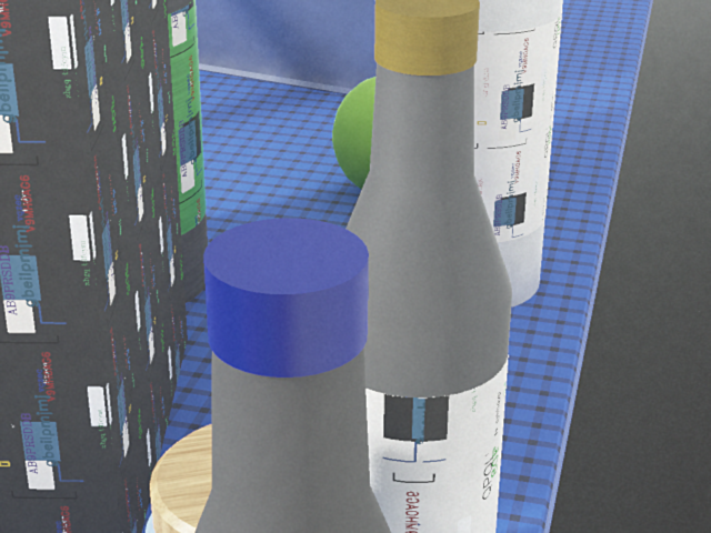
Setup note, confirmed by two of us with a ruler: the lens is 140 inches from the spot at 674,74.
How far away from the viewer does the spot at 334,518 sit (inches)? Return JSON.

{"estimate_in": 11.3}

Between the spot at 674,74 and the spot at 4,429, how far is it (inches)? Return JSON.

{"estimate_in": 127.9}

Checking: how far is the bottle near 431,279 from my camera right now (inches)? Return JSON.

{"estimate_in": 17.6}

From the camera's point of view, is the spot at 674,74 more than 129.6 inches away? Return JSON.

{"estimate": true}

